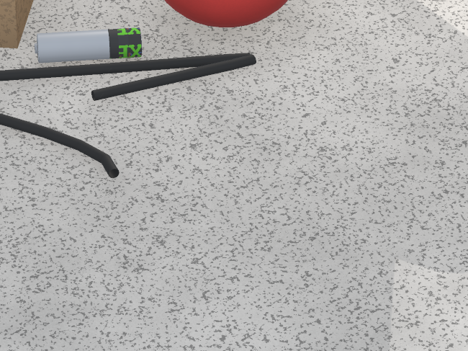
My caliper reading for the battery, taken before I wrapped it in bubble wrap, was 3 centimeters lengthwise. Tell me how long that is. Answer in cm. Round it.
Using the given value, 3 centimeters.
